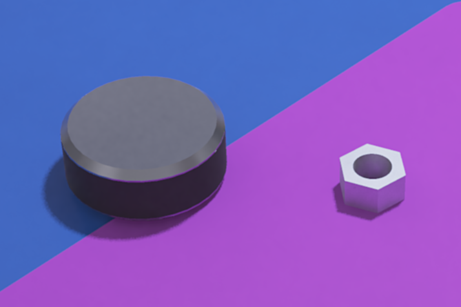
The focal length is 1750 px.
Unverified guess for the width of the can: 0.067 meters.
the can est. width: 0.083 meters
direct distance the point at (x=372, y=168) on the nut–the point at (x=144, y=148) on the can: 0.122 meters
